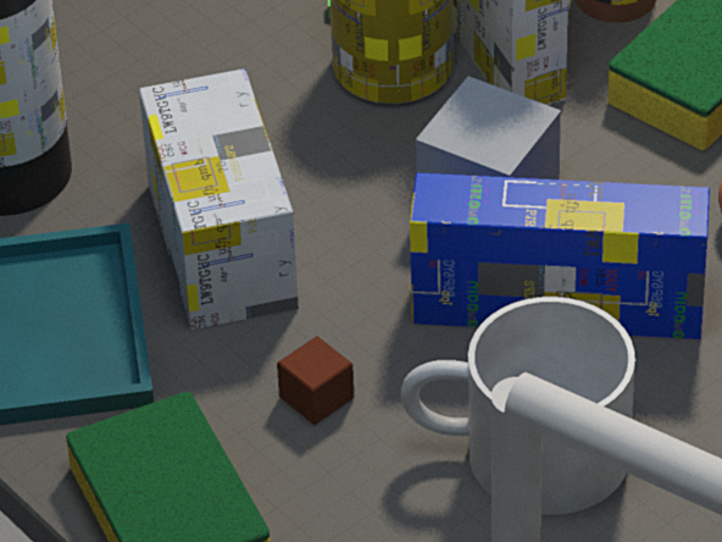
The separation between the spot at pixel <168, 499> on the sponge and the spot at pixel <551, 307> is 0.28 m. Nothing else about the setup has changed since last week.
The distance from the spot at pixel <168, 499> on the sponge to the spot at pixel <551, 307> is 0.28 m.
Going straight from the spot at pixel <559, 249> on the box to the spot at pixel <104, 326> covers 0.32 m.
